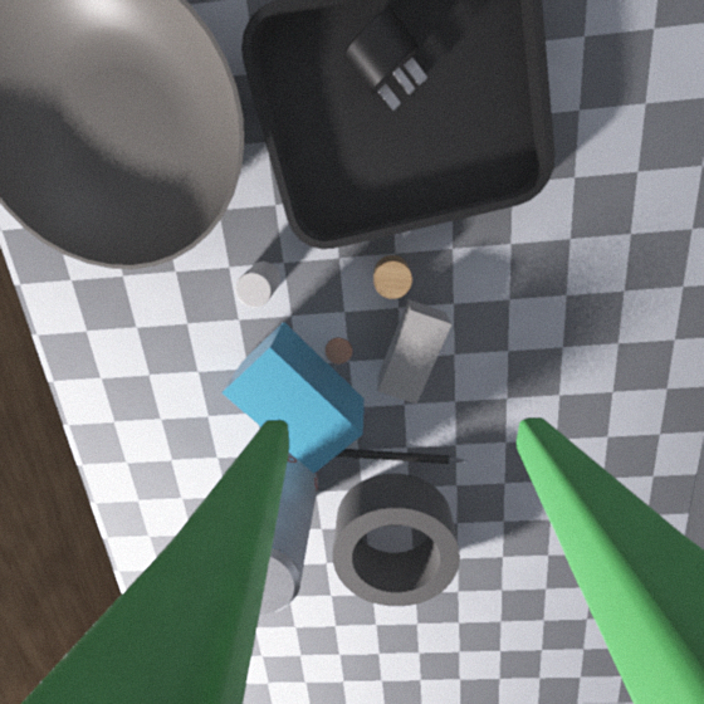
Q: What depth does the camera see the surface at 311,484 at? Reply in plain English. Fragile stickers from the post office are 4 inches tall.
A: The camera is 17 inches from the surface at 311,484.
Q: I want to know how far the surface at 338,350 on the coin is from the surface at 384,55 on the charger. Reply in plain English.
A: Estimated: 8 inches.
